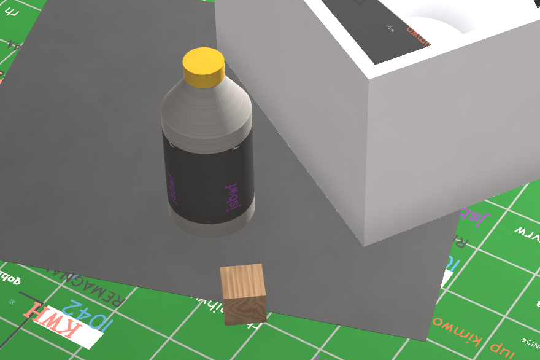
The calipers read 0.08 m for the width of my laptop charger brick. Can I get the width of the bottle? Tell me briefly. Width-wise, the bottle comes in at 0.07 m.
